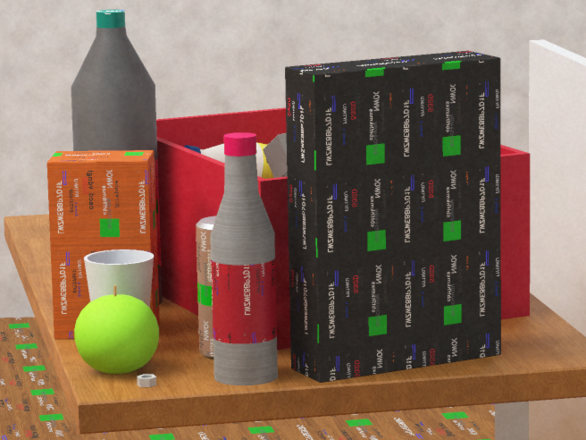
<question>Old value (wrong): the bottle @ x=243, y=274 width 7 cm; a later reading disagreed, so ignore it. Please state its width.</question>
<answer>about 6 cm</answer>
